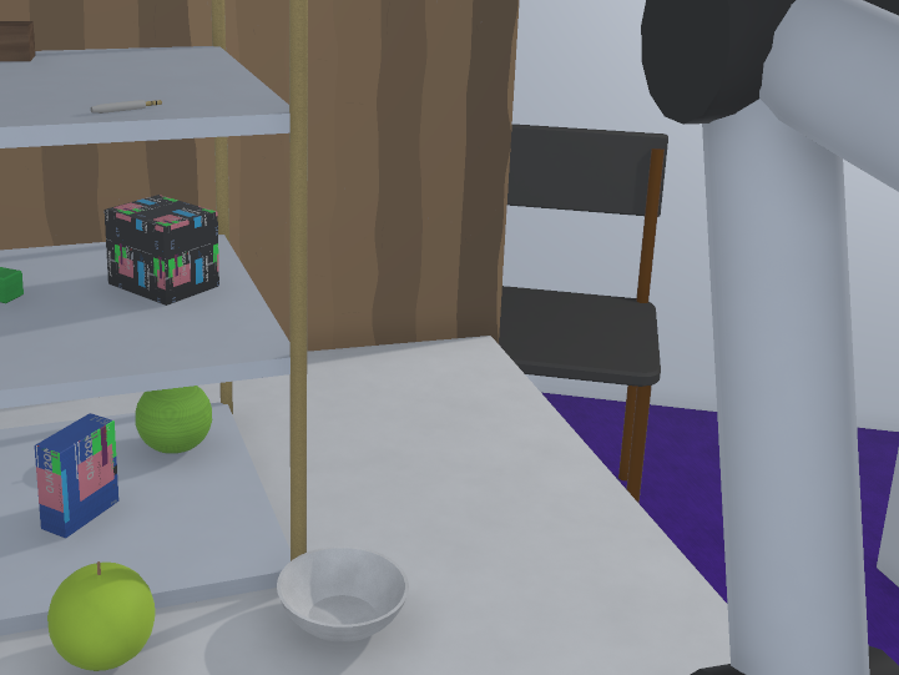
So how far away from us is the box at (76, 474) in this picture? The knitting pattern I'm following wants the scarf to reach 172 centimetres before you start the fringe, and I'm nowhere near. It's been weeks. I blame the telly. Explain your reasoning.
True span ≈ 7.3 cm
Edge pixels: (38, 479), (116, 472)
Apparent span = √((116 − 38)² + (479 − 472)²) = 78 px
Focal length ≈ 1120 px
Distance from the camera = focal length × true span ÷ apparent span = 1120 × 7.3 ÷ 78 = 104.8 cm
